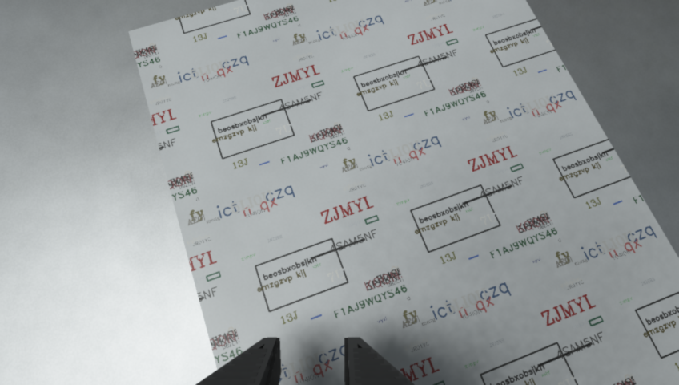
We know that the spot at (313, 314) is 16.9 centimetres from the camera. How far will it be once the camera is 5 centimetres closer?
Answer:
11.9 centimetres
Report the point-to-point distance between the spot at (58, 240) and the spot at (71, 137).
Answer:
4.6 centimetres
